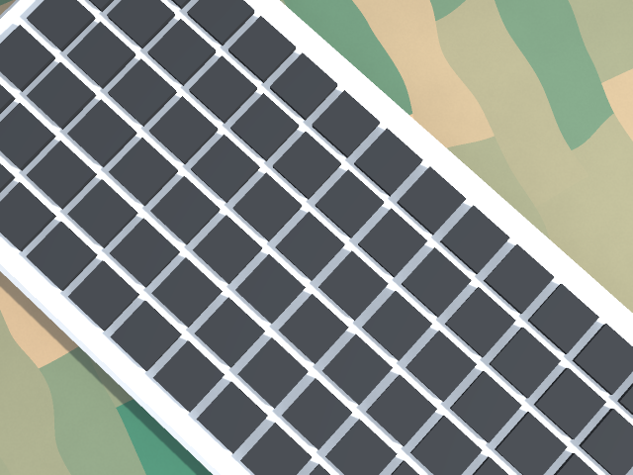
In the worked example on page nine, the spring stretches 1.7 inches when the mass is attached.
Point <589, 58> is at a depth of 13.6 inches.
